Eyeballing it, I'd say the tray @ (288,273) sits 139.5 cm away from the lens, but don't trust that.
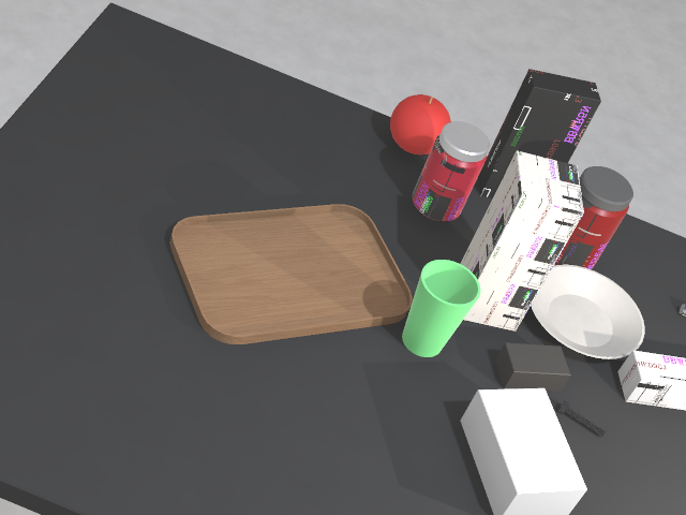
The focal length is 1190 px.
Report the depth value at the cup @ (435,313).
123.3 cm
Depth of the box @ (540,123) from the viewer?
142.8 cm
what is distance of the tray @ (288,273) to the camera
131.8 cm
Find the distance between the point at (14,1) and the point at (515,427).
200.6 cm
